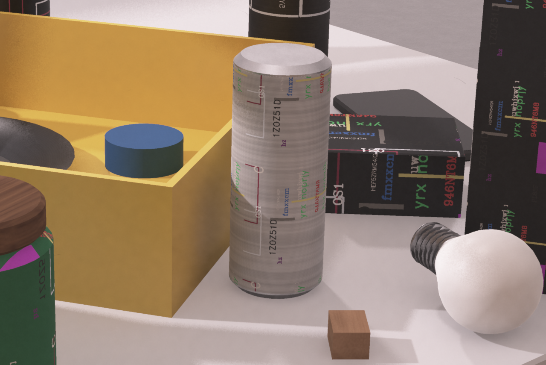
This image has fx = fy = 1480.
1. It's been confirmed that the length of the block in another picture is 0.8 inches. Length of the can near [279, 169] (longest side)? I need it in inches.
Approx. 5.5 inches.
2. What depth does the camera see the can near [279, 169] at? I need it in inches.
Approx. 31.2 inches.
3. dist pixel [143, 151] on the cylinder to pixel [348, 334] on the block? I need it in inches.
Approx. 10.8 inches.
